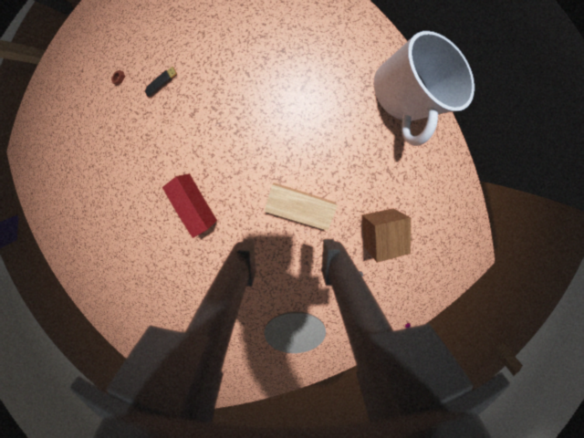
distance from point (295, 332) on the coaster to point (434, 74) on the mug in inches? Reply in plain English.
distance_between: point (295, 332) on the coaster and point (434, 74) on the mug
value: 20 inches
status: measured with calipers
The distance from point (295, 332) on the coaster to point (434, 74) on the mug is 20 inches.
